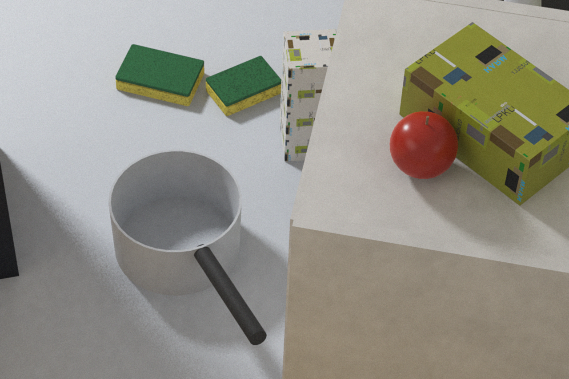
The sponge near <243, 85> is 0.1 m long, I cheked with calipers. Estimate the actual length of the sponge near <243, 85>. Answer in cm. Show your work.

Physical size ≈ 10.0 cm, as given
There's nothing to calculate: the length is 10.0 cm.
